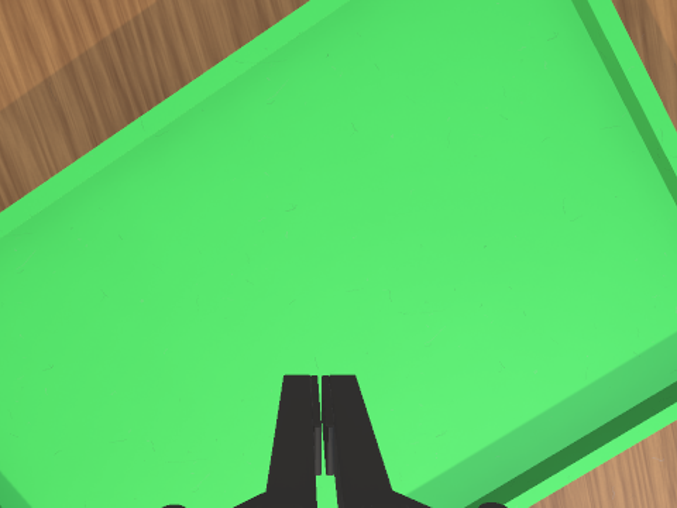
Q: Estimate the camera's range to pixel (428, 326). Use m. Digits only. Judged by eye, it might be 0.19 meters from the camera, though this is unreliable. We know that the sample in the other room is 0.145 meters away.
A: 0.22
